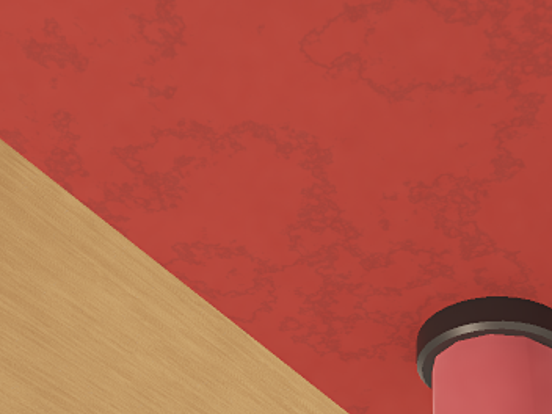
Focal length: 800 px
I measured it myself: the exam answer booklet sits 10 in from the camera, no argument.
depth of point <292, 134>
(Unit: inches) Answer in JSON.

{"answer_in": 14.7}

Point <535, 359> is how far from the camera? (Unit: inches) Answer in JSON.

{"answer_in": 16.8}

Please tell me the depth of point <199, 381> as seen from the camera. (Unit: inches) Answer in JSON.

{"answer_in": 83}

